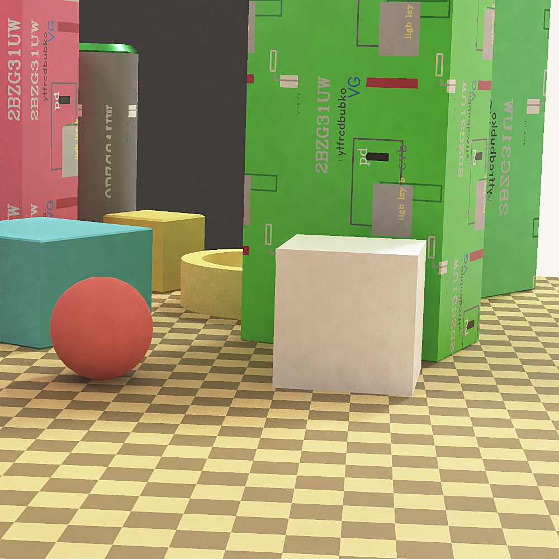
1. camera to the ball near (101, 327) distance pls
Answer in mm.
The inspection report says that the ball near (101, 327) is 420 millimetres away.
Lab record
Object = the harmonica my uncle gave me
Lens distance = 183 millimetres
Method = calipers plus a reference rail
420 millimetres
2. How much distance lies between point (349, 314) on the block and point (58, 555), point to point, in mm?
167 millimetres
